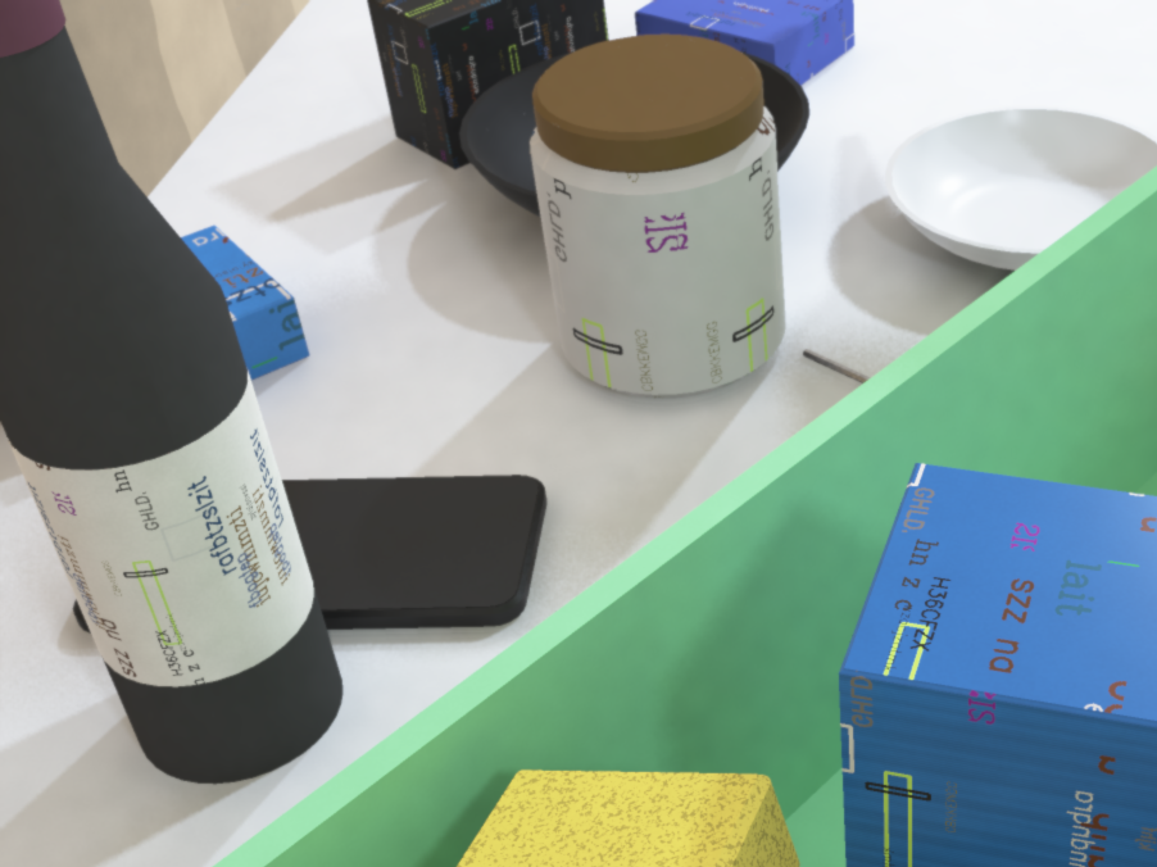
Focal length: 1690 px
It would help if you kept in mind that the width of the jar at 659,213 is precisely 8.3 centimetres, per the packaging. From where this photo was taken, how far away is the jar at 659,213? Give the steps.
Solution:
Actual size ≈ 8.3 cm (your figure)
Opposite edges: (542, 223), (779, 209)
Size in the image = √((779 - 542)² + (223 - 209)²) = 237 px
Distance from the camera = focal length · actual size / size in the image = 1690 · 8.3 / 237 = 59.2 cm
